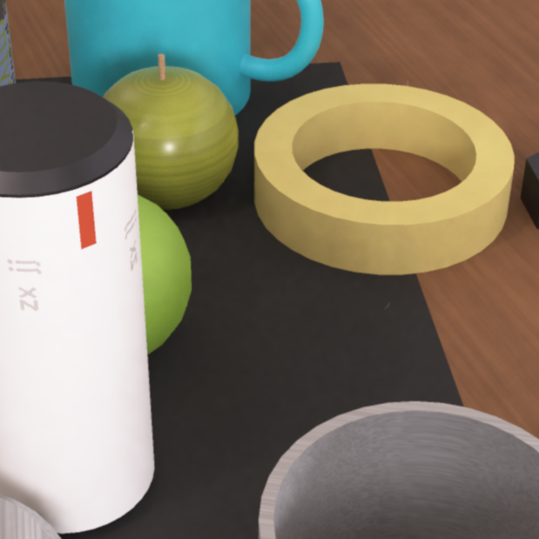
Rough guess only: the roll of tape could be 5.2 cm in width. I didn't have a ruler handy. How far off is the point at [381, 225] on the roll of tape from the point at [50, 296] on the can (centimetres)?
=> Around 18.4 cm.
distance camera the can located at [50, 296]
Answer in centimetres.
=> Around 34.5 cm.
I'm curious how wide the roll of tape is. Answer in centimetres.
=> Around 10.3 cm.
